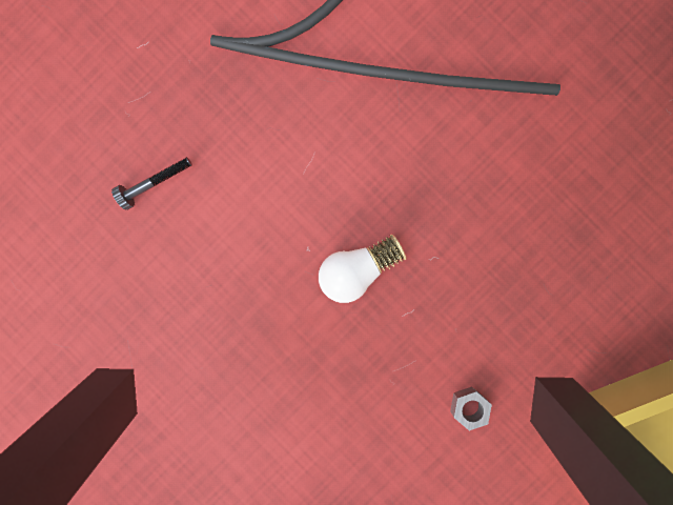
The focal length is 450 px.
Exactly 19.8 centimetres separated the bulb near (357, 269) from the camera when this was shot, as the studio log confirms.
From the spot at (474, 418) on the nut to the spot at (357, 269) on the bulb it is 9.2 centimetres.
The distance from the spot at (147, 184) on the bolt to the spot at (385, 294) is 12.5 centimetres.
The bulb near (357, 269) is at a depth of 19.8 centimetres.
